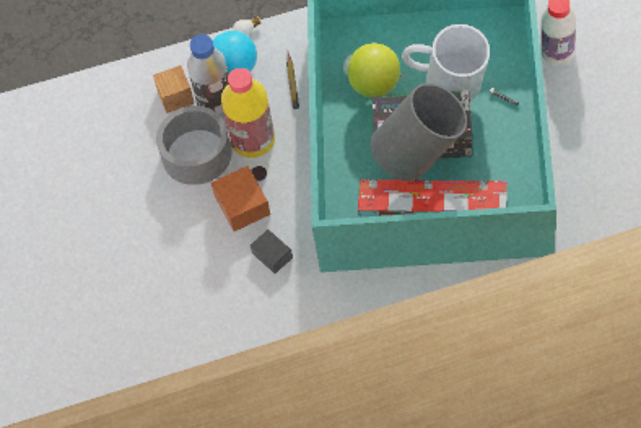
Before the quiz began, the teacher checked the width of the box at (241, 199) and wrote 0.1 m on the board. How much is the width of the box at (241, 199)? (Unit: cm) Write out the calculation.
Physical size ≈ 10.0 cm (from the question)
Answer: 10.0 cm
